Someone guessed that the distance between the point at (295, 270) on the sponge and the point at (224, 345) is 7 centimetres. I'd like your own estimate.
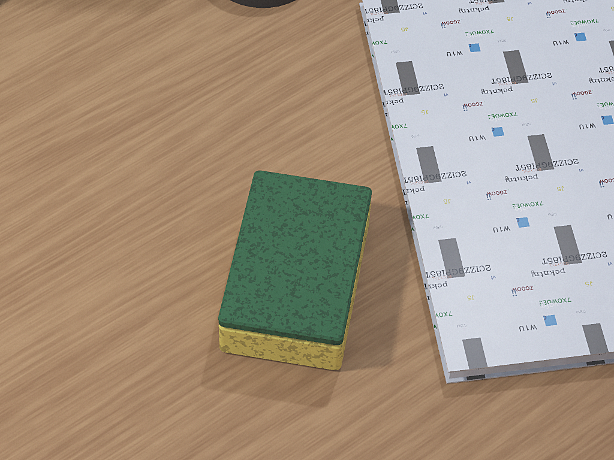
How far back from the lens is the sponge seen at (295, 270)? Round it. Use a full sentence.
Relative to the camera, the sponge seen at (295, 270) sits at a depth of 81 centimetres.

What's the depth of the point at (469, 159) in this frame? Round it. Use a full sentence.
The point at (469, 159) is at a depth of 87 centimetres.

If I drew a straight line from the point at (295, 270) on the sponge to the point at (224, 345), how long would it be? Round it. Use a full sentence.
The 3D distance between the point at (295, 270) on the sponge and the point at (224, 345) comes to 5 centimetres.

